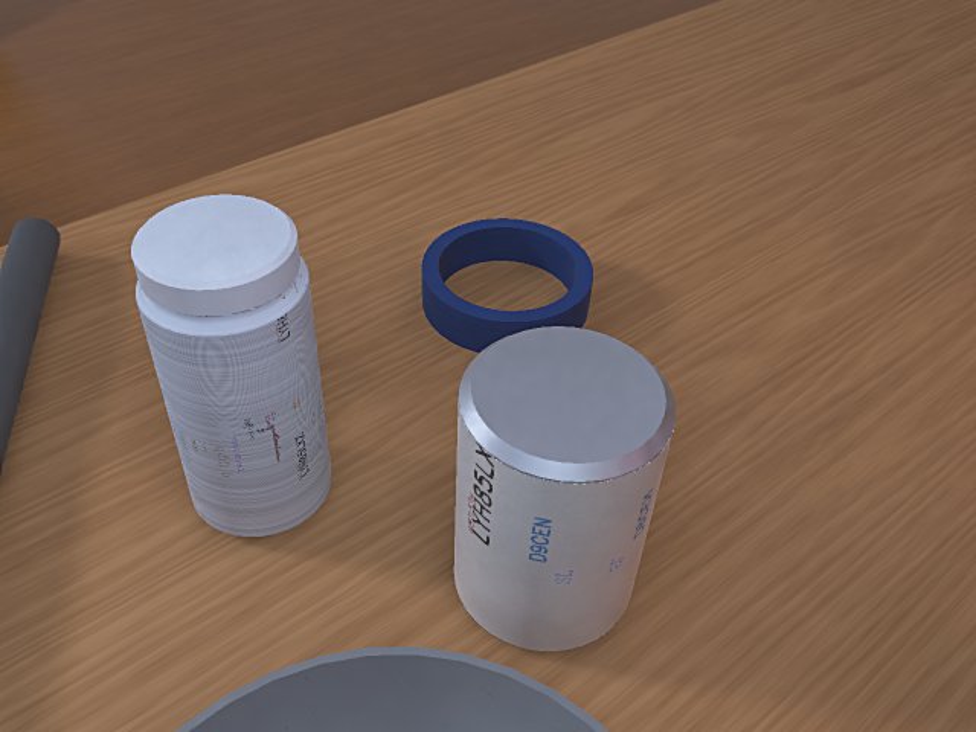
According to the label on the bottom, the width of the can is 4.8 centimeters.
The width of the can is 4.8 centimeters.
